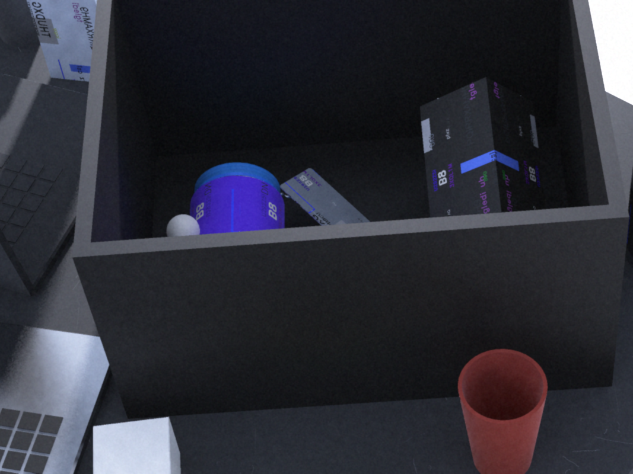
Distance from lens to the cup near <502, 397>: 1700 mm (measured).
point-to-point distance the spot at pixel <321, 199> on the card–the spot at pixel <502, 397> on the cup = 366 mm.
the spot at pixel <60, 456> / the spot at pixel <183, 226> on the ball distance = 292 mm.
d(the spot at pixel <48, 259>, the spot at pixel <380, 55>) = 476 mm.
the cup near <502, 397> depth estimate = 1700 mm.
